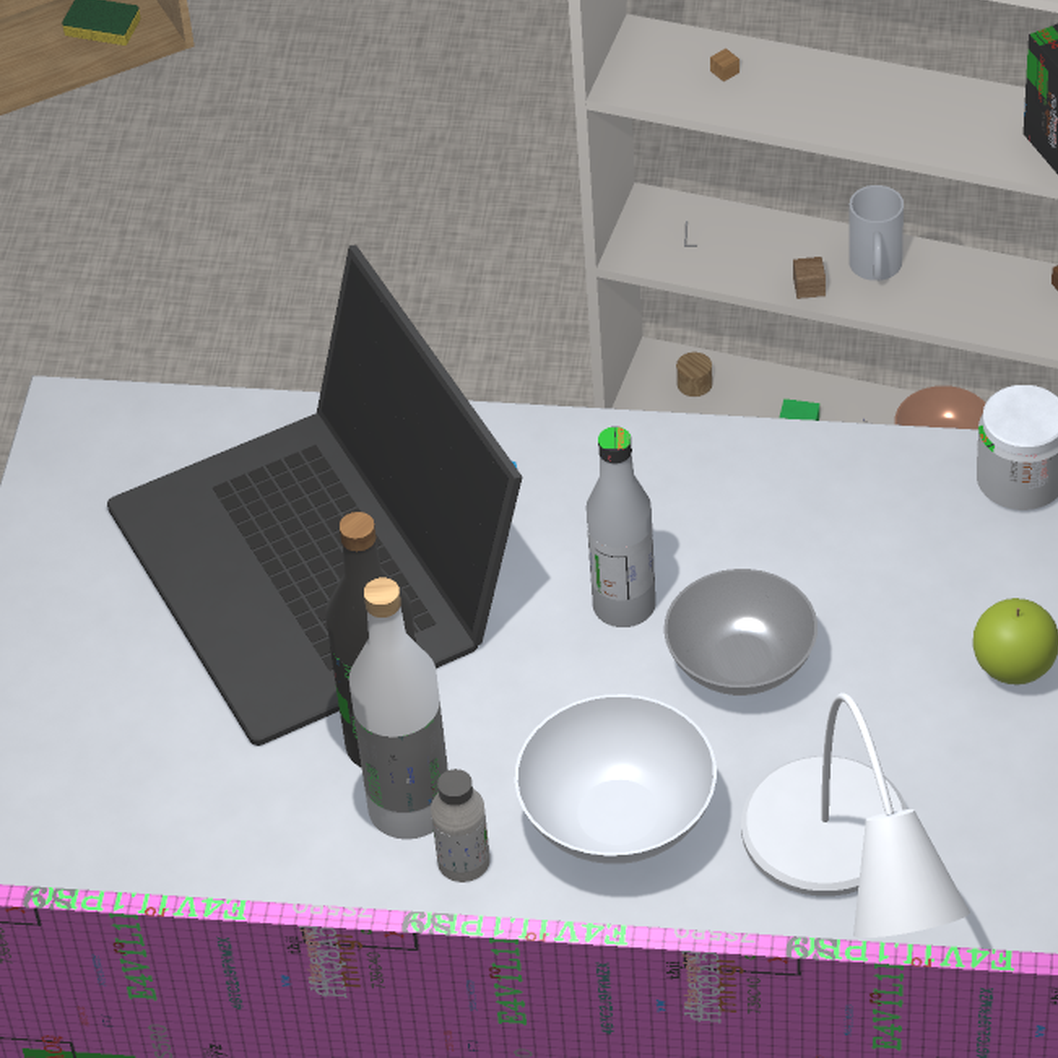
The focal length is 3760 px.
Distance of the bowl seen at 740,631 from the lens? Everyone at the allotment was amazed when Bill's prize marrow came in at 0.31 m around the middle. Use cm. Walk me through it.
Actual span ≈ 14.0 cm
Edge pixels: (665, 632), (816, 632)
Apparent span = 816 − 665 = 151 px
Distance = focal length × actual span / apparent span = 3760 × 14.0 / 151 = 348.6 cm
